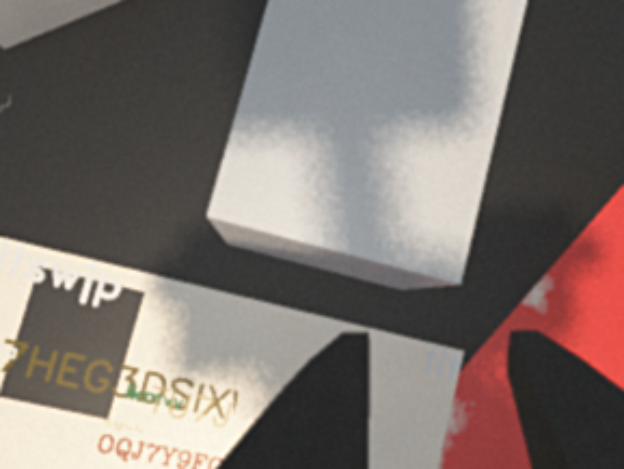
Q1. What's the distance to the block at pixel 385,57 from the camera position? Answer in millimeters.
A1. about 125 millimeters

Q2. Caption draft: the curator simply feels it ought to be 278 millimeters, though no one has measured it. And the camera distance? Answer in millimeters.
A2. about 125 millimeters

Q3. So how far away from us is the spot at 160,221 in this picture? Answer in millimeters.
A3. about 175 millimeters

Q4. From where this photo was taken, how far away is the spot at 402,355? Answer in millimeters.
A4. about 175 millimeters

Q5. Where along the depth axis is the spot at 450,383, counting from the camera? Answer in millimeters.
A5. about 175 millimeters

